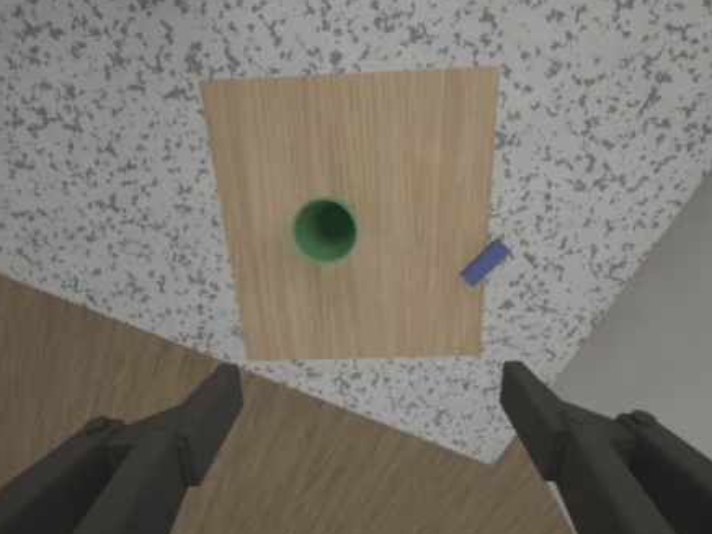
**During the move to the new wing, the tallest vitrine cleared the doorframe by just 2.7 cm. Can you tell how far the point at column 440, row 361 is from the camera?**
about 48 cm

